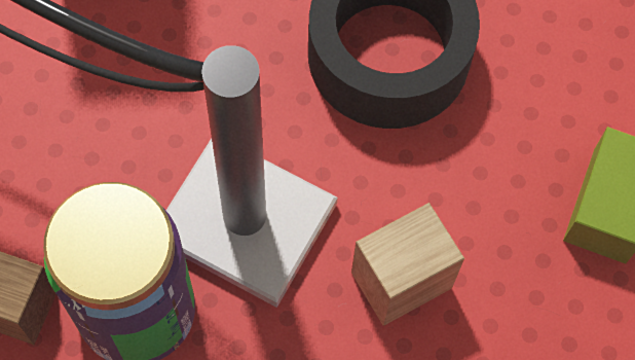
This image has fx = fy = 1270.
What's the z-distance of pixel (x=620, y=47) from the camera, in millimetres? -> Around 870 millimeters.
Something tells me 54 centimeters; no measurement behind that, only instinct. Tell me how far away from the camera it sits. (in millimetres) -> Around 870 millimeters.
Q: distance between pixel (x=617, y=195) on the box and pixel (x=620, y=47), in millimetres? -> Around 131 millimeters.
